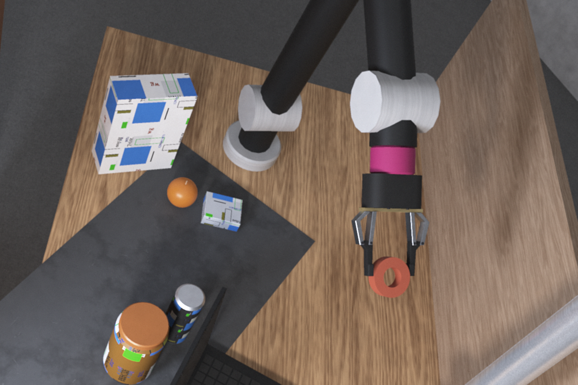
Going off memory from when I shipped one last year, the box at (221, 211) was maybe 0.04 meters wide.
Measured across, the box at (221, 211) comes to 0.08 meters.
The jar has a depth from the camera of 1.3 meters.
